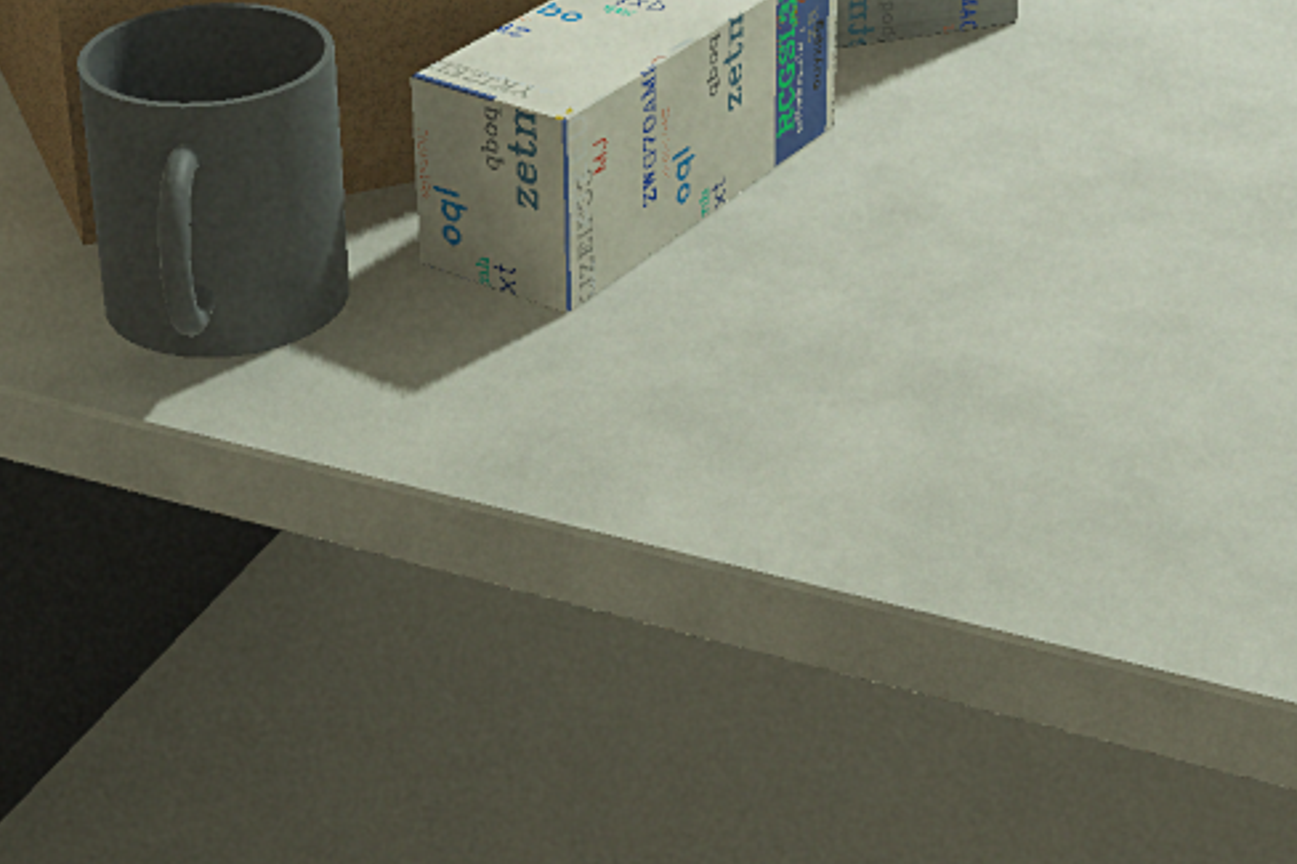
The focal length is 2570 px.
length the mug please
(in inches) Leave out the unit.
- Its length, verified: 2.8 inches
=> 2.8
